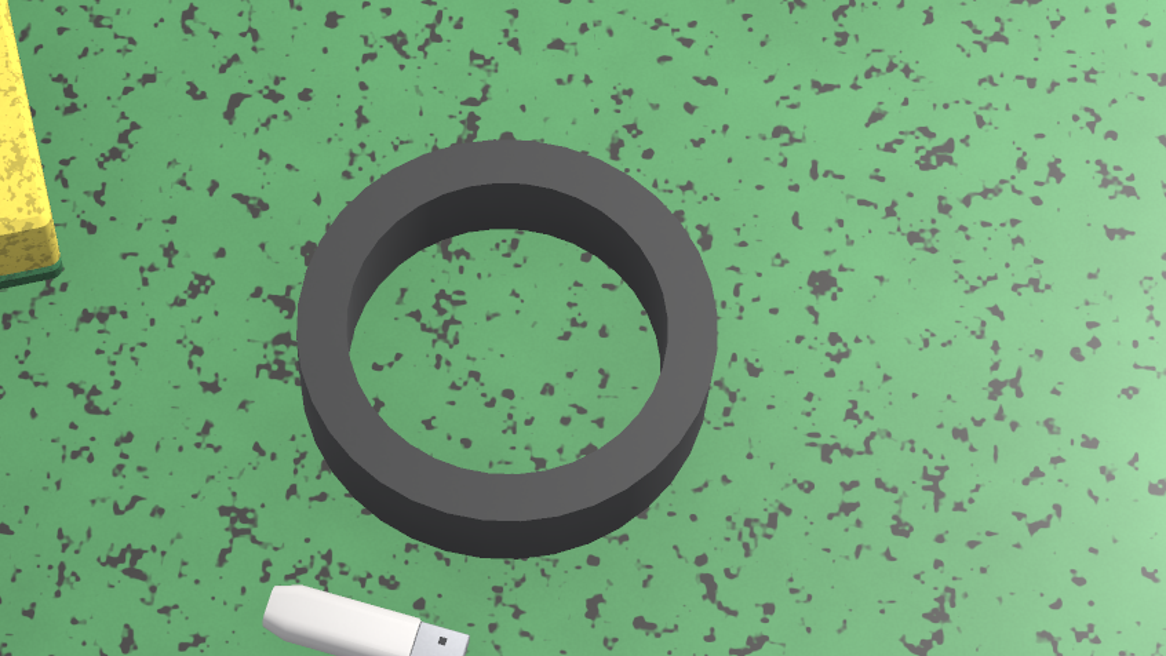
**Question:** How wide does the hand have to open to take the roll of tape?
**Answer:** Edge to edge, the roll of tape spans 9.9 cm.

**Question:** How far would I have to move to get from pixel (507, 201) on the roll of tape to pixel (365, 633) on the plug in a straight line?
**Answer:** The segment joining pixel (507, 201) on the roll of tape and pixel (365, 633) on the plug has a length of 11.5 cm.

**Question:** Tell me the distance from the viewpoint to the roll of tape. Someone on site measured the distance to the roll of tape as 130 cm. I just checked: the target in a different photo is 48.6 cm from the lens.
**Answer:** The roll of tape has a depth from the camera of 130 cm.

